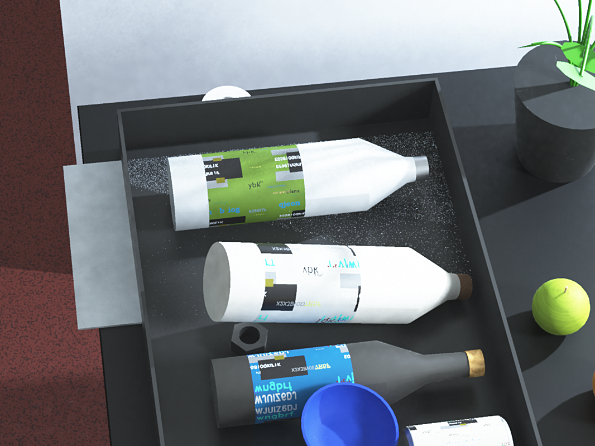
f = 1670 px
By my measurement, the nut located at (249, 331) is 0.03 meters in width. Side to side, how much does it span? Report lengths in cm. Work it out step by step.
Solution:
Physical size ≈ 3.0 cm (from the question)
So the width is 3.0 cm.
